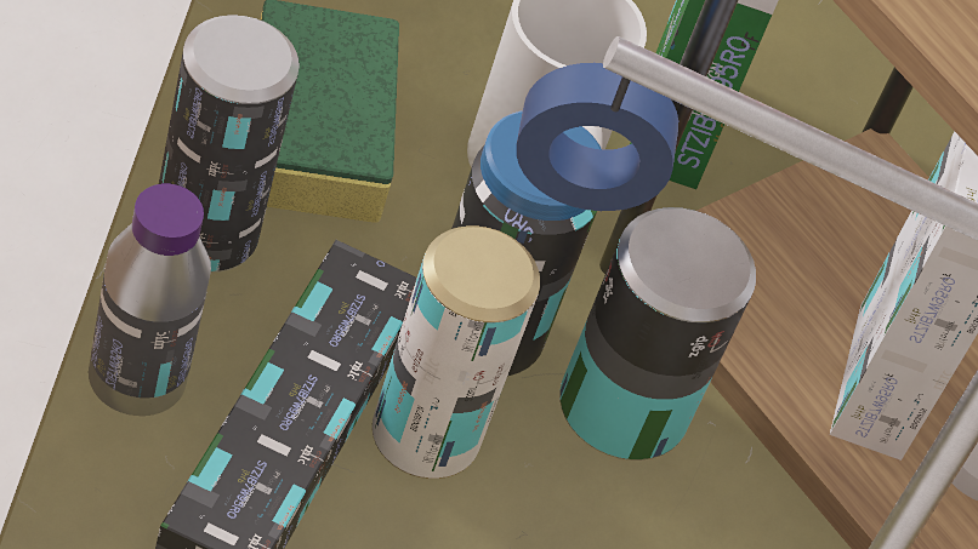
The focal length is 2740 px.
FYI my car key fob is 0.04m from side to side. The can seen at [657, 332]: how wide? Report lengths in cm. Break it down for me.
Depth ≈ 127.3 cm
Edges: (593, 304), (717, 363)
Span in the image = √((717 - 593)² + (363 - 304)²) = 137 px
Physical span = depth × span in the image / focal length = 127.3 × 137 / 2740 = 6.4 cm
